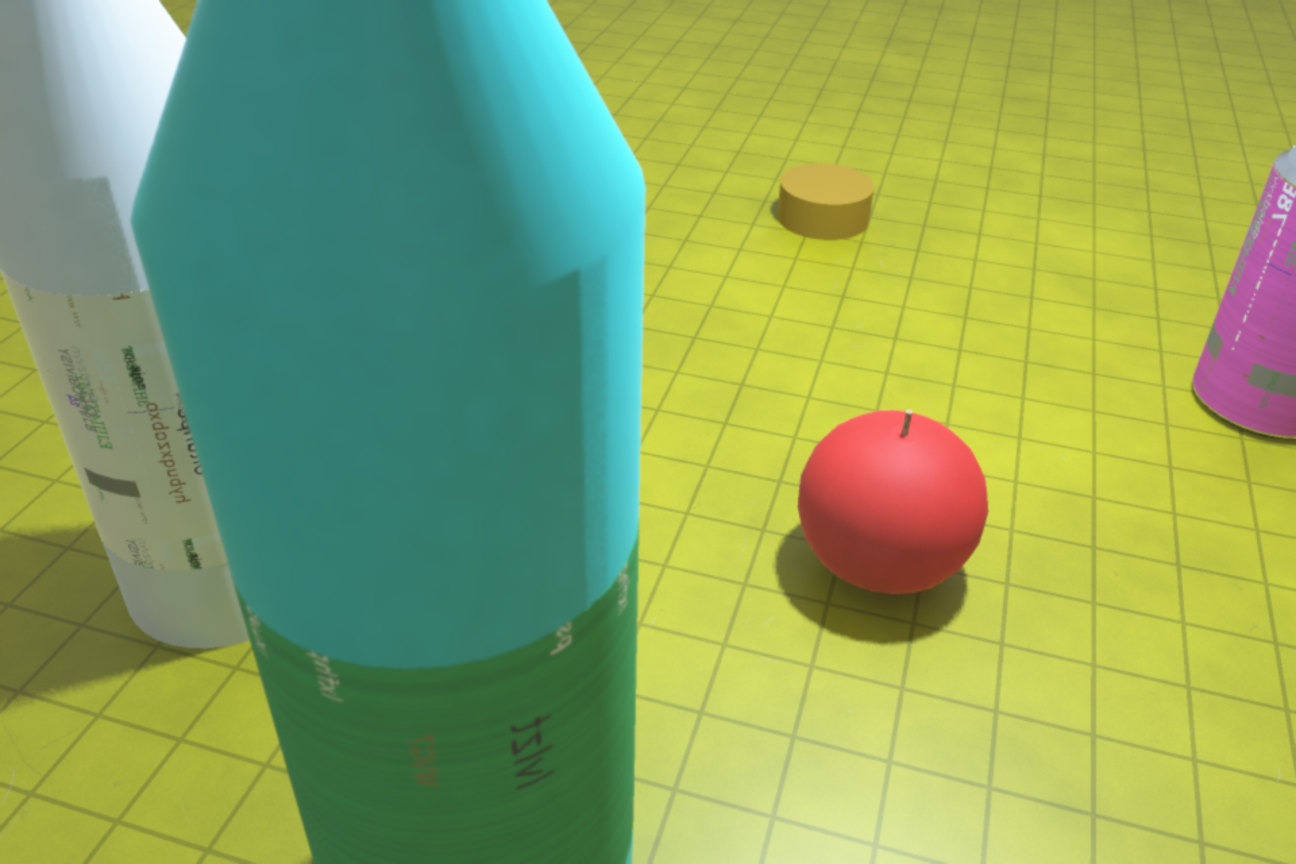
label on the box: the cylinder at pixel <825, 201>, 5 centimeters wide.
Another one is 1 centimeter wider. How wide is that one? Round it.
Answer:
6 centimeters
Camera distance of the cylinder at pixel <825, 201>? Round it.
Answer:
~63 centimeters
